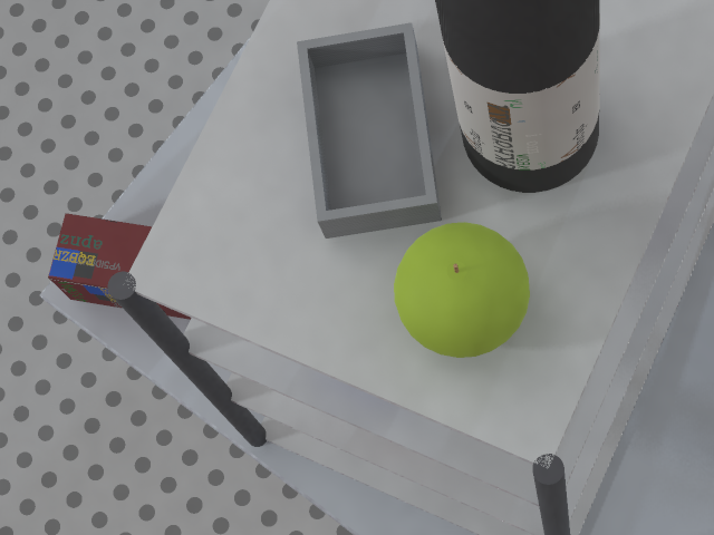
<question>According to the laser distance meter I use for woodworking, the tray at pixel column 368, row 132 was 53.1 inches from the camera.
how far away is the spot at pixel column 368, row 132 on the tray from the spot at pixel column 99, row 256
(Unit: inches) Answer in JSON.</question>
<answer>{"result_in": 24.1}</answer>
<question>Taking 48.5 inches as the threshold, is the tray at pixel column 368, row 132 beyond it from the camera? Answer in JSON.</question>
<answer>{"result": true}</answer>
